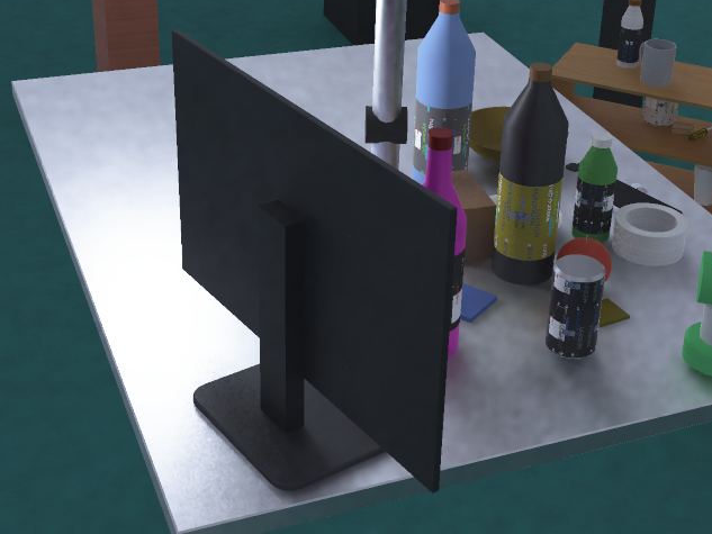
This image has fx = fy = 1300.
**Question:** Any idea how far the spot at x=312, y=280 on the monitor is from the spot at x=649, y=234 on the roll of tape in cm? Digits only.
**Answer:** 65

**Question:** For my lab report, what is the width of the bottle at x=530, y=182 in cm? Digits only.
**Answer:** 9

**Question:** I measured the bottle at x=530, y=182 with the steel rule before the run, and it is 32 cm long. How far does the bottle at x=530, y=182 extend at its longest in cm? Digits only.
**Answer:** 32

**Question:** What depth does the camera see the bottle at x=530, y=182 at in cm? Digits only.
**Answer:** 177

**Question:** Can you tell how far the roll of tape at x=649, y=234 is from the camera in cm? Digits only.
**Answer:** 189

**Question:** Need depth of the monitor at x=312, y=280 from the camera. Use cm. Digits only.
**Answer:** 141

